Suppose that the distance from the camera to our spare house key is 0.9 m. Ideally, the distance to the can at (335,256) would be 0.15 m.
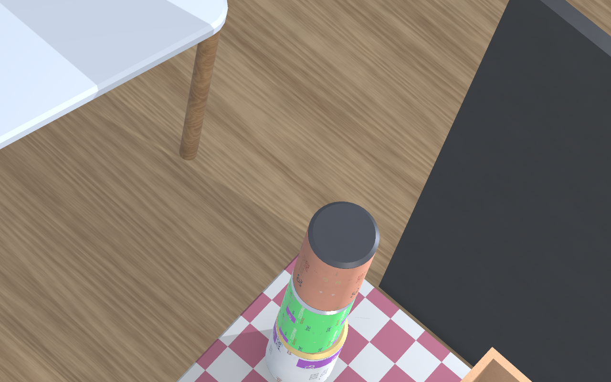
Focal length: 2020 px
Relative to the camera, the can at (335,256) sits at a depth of 1.83 m.
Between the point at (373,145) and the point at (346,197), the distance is 0.1 m.
